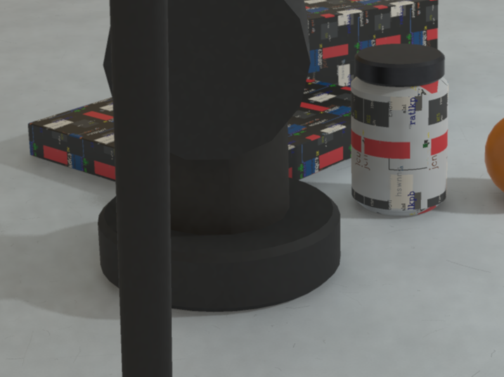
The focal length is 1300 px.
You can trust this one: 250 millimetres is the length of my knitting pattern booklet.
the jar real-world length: 112 millimetres
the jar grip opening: 60 millimetres
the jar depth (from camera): 818 millimetres
